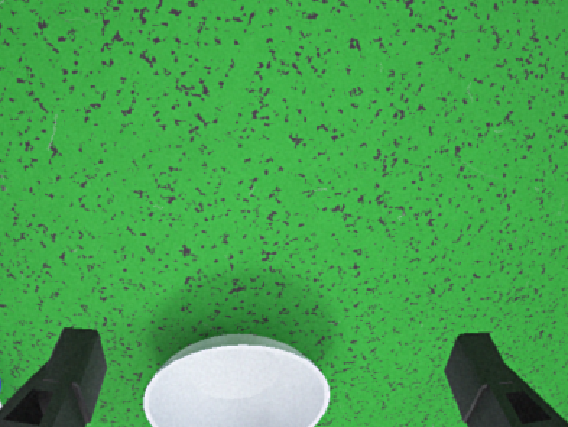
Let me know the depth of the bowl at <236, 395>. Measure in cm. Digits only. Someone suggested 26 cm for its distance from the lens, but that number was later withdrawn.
30.3
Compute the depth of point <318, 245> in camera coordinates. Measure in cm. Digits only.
25.2
